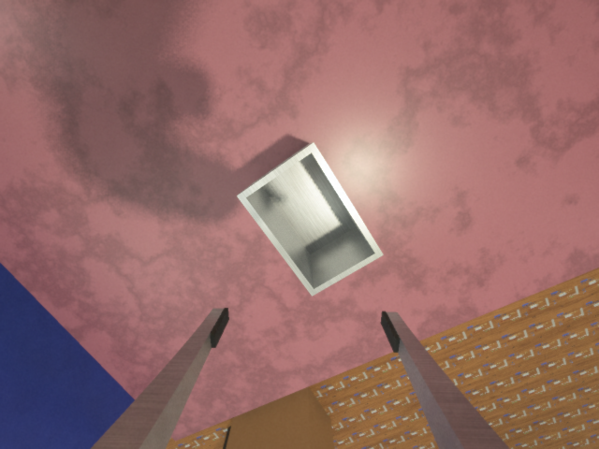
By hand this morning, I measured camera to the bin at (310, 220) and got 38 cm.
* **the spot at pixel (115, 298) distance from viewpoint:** 42 cm
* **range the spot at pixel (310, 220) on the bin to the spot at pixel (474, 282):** 29 cm
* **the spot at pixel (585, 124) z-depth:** 34 cm
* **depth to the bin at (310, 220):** 38 cm
